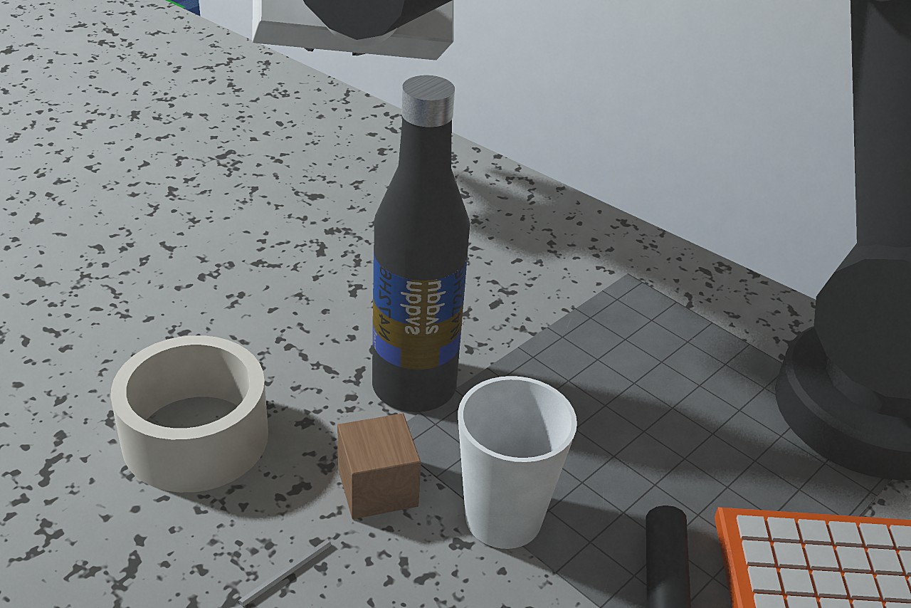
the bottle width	5.8 cm
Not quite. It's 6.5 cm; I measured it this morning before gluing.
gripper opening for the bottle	6.5 cm
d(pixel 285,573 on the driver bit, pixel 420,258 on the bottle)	22.5 cm
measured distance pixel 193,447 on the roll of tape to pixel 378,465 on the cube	12.6 cm
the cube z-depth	70.3 cm
